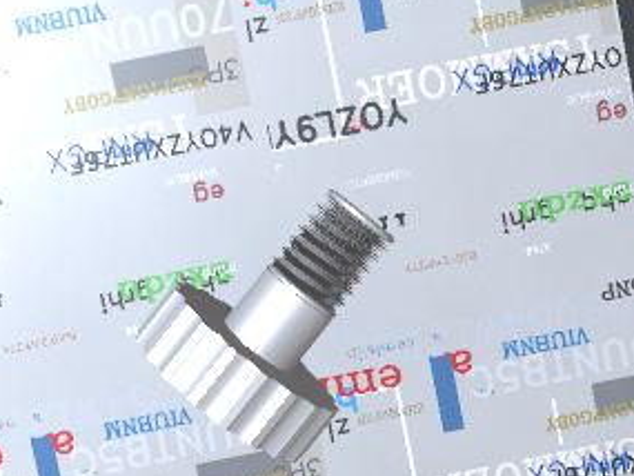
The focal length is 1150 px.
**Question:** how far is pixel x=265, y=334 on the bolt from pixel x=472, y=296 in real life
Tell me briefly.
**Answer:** It's about 4.9 cm.

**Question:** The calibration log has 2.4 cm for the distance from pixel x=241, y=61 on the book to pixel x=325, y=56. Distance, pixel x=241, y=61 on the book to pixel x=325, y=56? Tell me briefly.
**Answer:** I get 2.4 cm.

